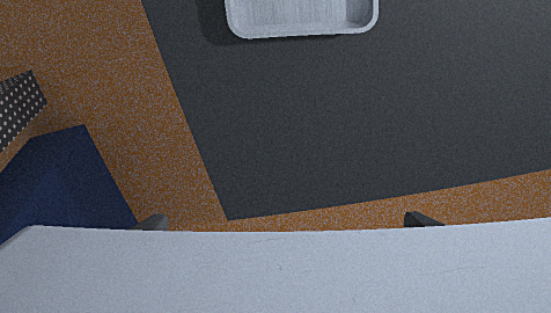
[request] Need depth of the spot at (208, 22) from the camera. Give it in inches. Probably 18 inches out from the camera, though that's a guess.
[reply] 15.9 inches
